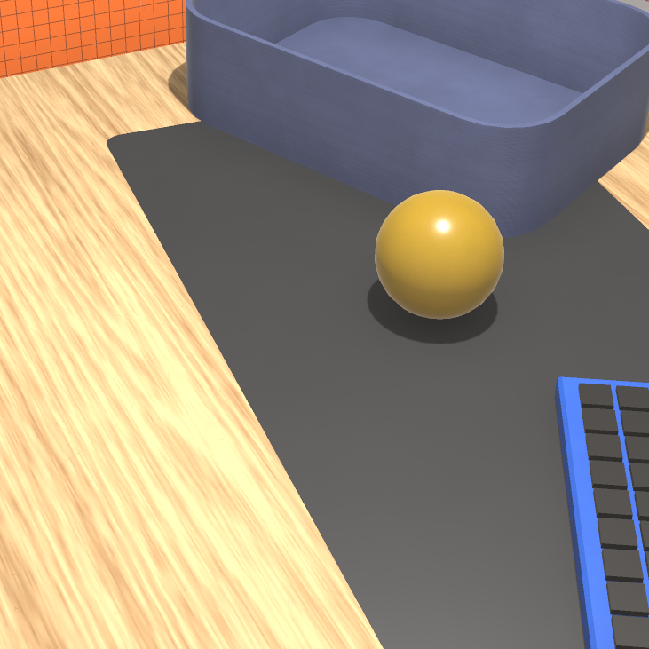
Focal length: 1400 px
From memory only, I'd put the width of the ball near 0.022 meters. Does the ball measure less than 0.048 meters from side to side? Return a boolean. False
